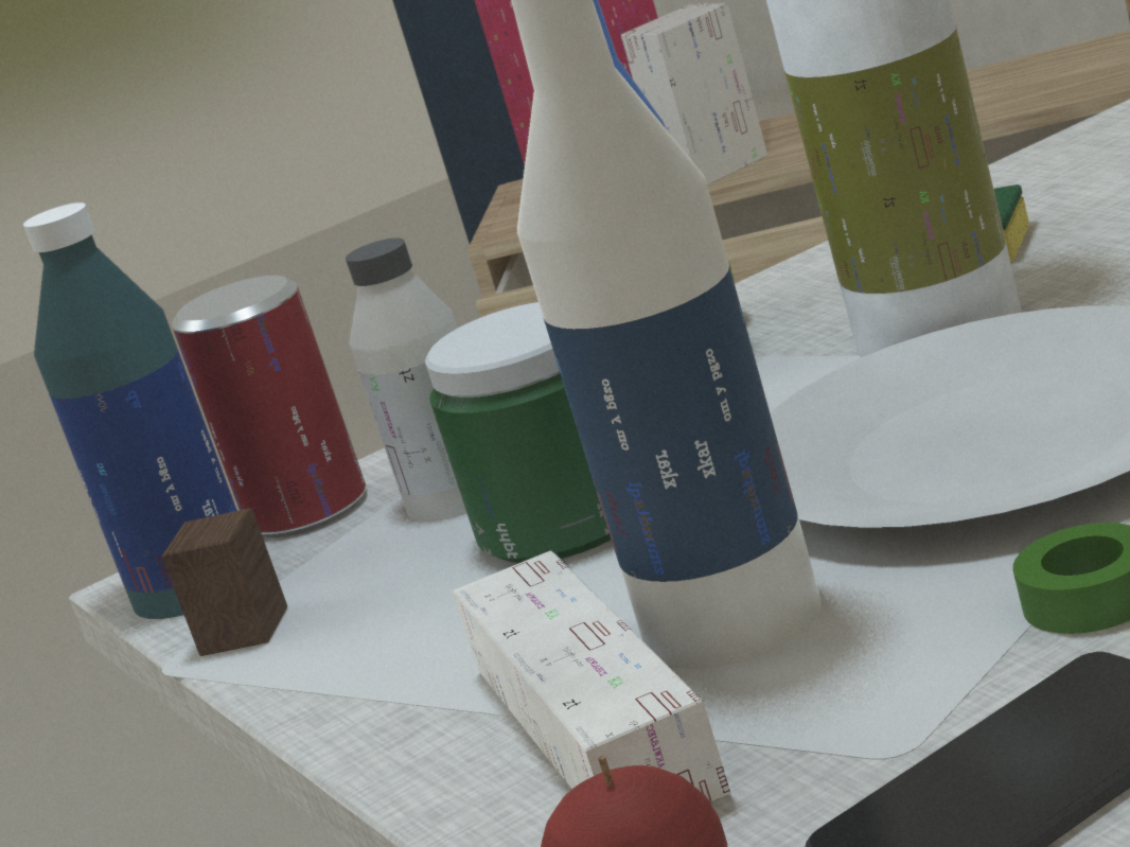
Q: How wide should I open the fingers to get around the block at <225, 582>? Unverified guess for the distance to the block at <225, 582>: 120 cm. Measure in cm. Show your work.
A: Distance ~ 109.8 cm
Edge pixels: (178, 599), (273, 565)
Apparent size = sqrt((273 - 178)**2 + (599 - 565)**2) = 101 px
Focal length ~ 2370 px
Physical size = distance * apparent size / focal length = 109.8 * 101 / 2370 = 4.7 cm
